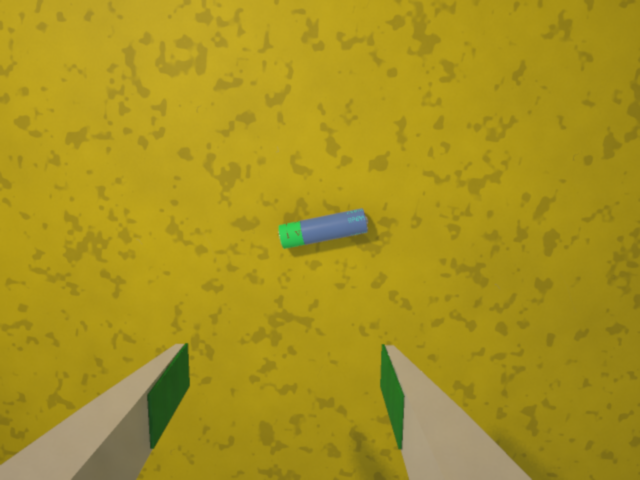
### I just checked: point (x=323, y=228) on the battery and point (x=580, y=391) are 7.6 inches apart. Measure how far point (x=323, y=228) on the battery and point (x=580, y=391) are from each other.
7.6 inches

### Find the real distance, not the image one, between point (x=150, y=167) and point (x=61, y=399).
6.4 inches

